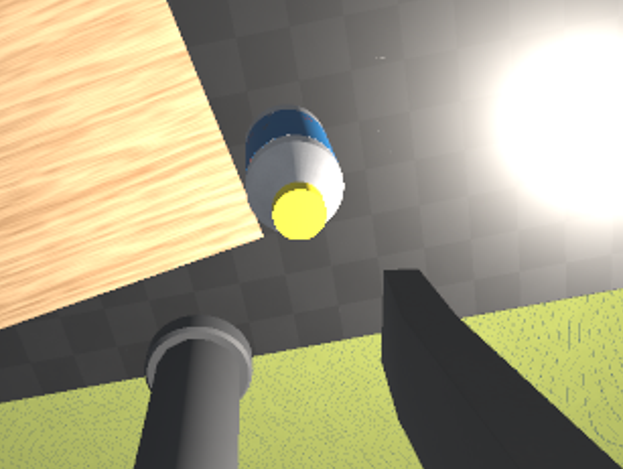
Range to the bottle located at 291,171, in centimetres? 37.2 centimeters
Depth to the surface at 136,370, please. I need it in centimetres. 55.2 centimeters
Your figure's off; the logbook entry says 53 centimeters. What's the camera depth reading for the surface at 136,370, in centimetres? 53 centimeters
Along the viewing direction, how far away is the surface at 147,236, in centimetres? 48.1 centimeters
